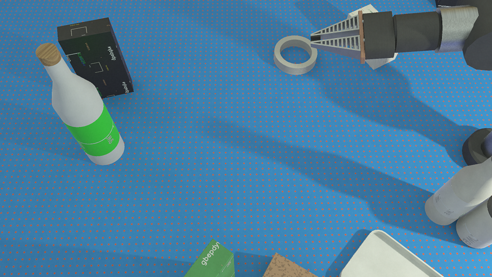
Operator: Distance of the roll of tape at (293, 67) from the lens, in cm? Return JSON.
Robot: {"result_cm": 93}
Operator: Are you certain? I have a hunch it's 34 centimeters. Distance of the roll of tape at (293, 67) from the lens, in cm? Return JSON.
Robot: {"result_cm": 93}
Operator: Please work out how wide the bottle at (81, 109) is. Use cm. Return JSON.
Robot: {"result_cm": 7}
